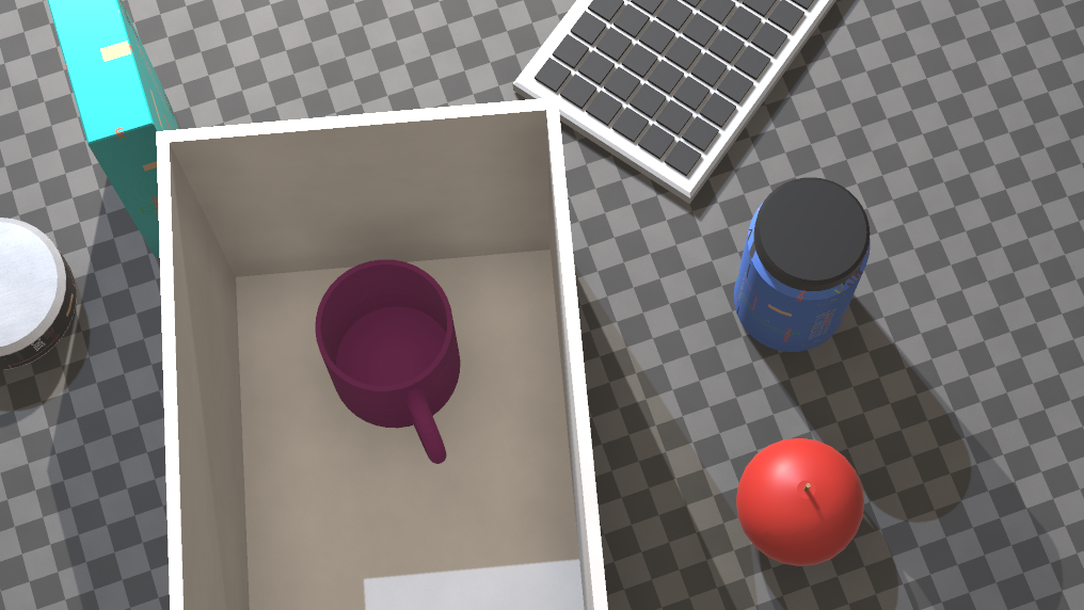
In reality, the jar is 6.3 cm wide.
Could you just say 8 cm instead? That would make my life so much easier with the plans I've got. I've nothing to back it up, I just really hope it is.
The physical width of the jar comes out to 6.3 cm.
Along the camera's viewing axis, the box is 107.6 cm out.
